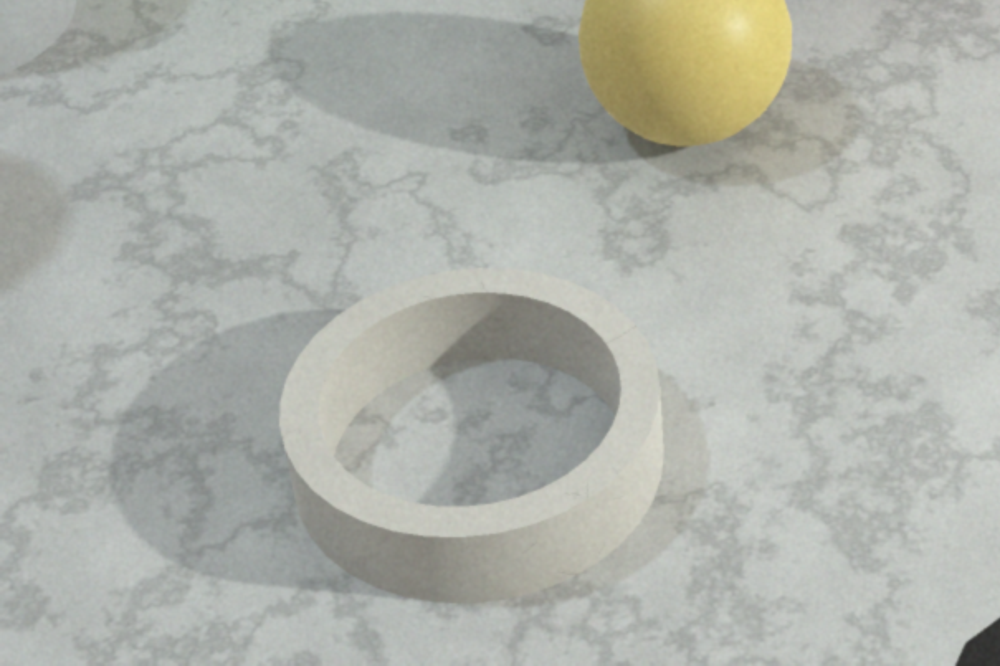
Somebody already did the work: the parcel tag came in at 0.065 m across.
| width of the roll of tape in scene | 0.092 m. |
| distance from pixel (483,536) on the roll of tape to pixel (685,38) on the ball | 0.169 m. |
